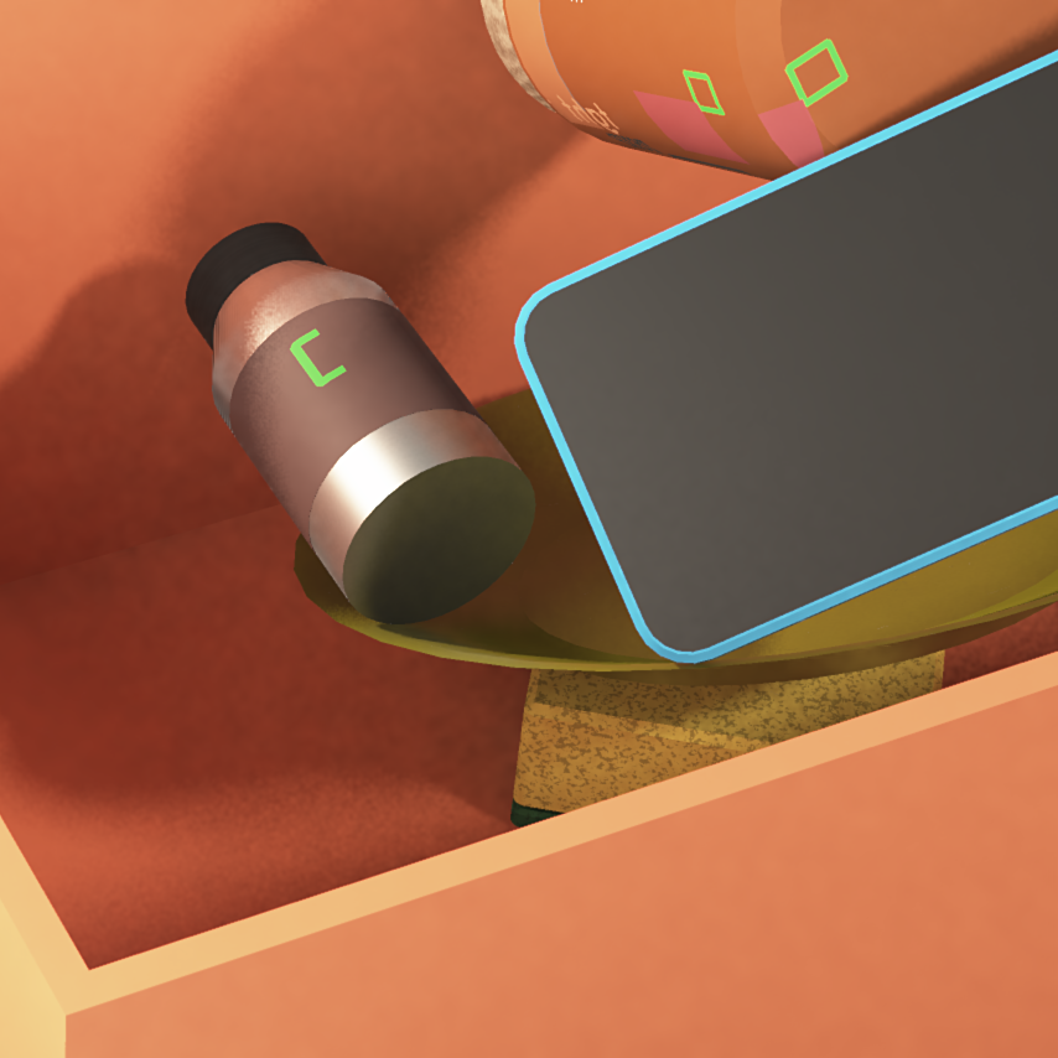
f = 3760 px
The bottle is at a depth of 0.732 m.
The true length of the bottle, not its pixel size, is 0.094 m.
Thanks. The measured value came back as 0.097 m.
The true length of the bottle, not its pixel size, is 0.097 m.
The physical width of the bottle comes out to 0.043 m.
